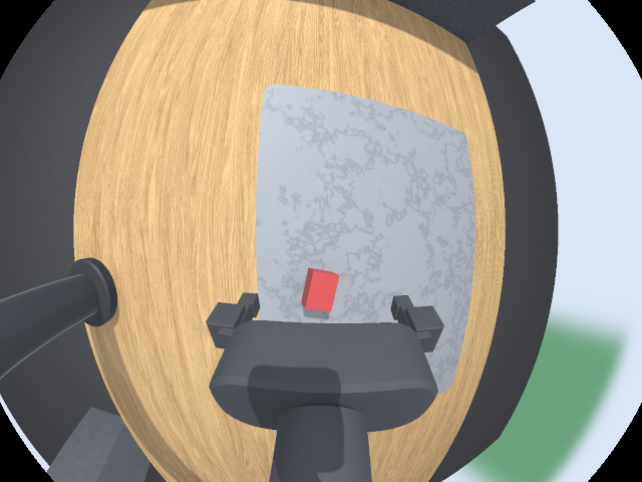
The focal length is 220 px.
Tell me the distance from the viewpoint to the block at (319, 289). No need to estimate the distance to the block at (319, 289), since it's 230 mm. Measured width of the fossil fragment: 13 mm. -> The block at (319, 289) has a depth from the camera of 230 mm.
